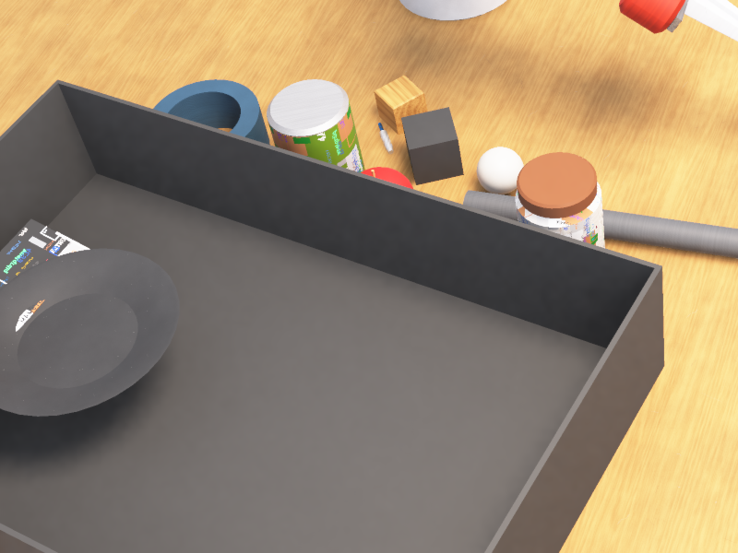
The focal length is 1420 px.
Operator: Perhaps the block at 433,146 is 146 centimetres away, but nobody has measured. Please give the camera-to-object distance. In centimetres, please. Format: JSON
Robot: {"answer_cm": 128.5}
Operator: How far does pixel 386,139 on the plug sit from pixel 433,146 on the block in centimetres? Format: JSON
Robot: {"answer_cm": 8.3}
